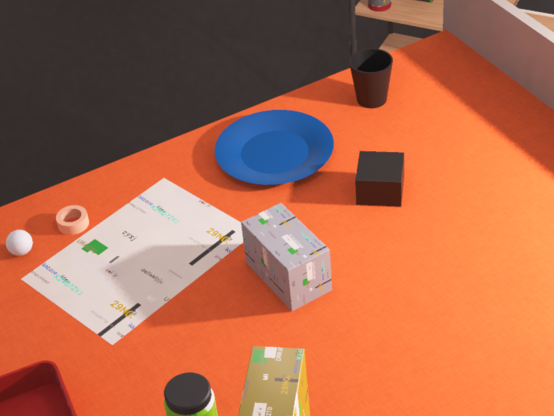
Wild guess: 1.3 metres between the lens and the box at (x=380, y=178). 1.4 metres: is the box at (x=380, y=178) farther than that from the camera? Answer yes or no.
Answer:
Yes.
